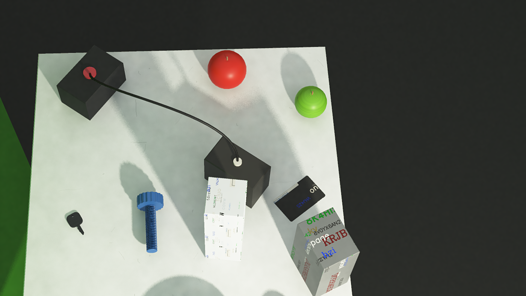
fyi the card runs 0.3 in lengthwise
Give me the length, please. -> That 0.3 in doesn't fit this picture. I'd estimate 0.3 ft.
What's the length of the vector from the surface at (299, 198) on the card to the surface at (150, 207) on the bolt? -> Looks like 0.9 ft.
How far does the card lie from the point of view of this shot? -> Close to 5.4 ft.
